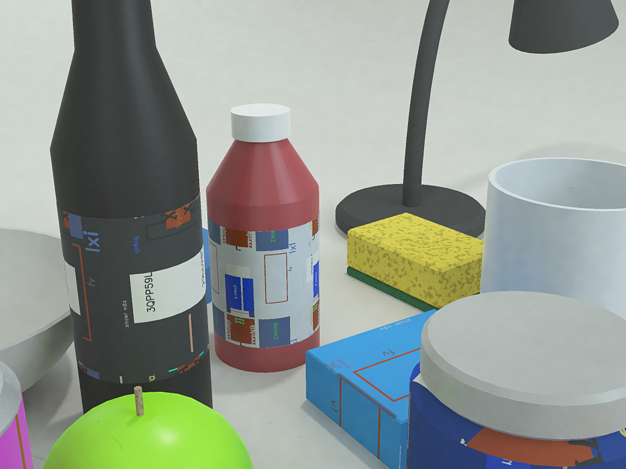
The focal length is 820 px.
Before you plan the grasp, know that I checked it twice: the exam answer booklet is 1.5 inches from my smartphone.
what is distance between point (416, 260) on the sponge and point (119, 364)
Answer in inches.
8.3 inches
